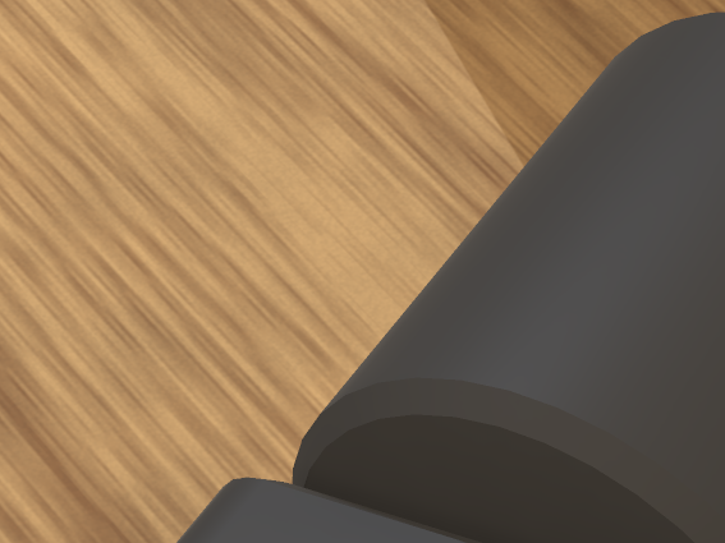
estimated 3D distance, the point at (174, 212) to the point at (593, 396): 8 in.
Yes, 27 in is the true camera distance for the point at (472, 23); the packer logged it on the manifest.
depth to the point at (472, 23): 27 in.
